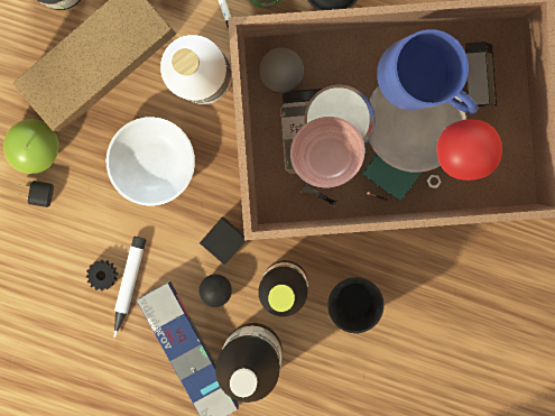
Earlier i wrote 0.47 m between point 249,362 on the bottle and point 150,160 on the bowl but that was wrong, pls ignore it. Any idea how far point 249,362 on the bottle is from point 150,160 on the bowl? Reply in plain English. The straight-line distance between point 249,362 on the bottle and point 150,160 on the bowl is 0.36 m.
